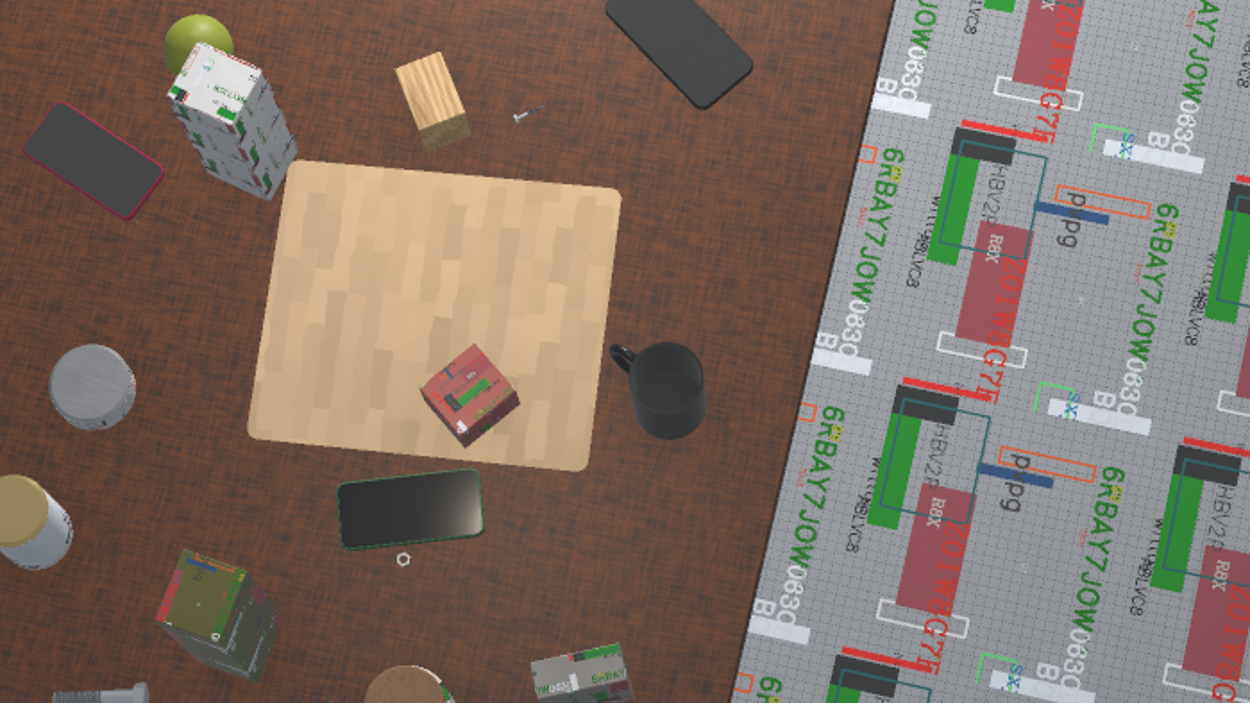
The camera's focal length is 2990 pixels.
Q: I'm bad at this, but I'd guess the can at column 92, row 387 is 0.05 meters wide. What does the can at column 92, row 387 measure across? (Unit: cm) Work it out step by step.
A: Depth ≈ 306.6 cm
Edge pixels: (63, 416), (122, 358)
Size in the image = sqrt((122 - 63)^2 + (416 - 358)^2) = 83 px
Physical size = depth * size in the image / focal length = 306.6 * 83 / 2990 = 8.5 cm
